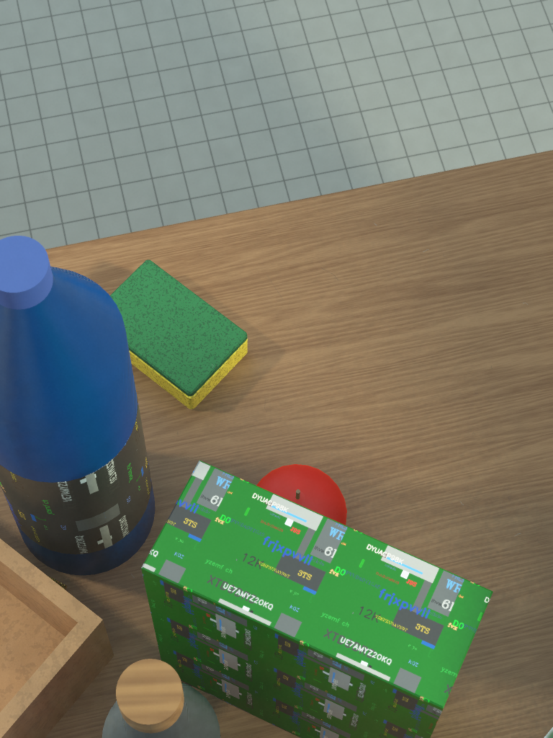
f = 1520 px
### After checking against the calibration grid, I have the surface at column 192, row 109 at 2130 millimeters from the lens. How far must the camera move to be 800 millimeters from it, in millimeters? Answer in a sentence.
That would be 1330 millimeters.

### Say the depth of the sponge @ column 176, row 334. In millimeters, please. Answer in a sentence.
Relative to the camera, the sponge @ column 176, row 334 sits at a depth of 1119 millimeters.

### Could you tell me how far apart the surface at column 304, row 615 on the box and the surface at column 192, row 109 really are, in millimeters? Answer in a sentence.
The straight-line distance between the surface at column 304, row 615 on the box and the surface at column 192, row 109 is 1400 millimeters.

